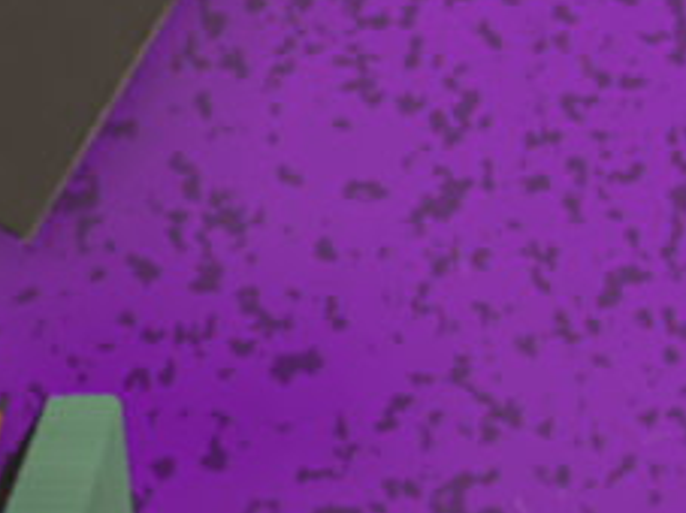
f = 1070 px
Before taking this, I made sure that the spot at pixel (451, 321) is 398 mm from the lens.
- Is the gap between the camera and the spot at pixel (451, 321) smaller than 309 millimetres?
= Nope.
